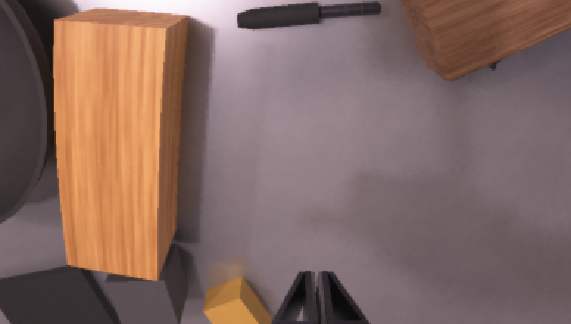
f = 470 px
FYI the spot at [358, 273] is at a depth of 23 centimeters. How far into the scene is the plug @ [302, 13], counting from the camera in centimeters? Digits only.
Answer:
17
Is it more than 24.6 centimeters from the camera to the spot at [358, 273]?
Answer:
Nope
